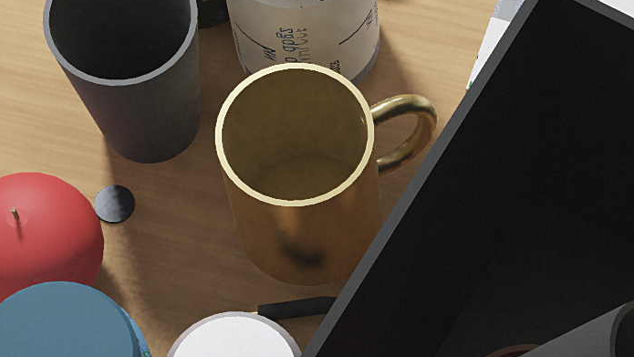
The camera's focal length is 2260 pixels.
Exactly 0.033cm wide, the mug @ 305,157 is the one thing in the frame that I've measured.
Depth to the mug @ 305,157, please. Its depth is about 119.3cm.
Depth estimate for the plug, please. It's about 115.9cm away.
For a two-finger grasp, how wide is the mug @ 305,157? 0.033cm can't be right. It looks like about 9.6cm.
